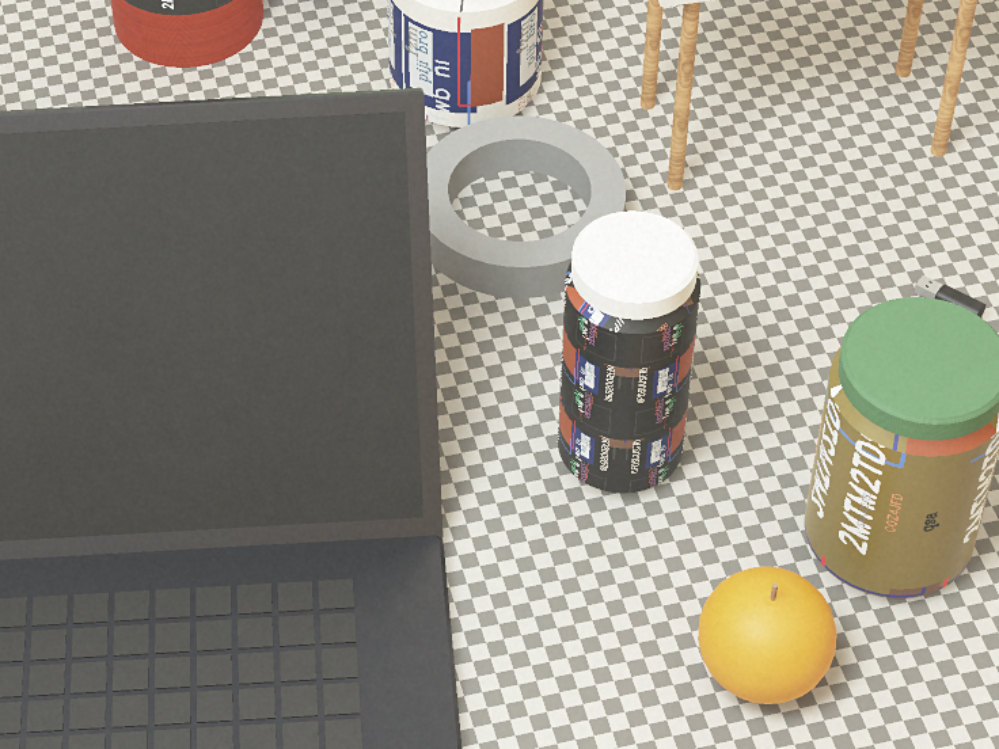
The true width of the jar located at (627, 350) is 60 mm.
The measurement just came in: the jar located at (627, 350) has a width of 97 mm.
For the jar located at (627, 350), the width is 97 mm.
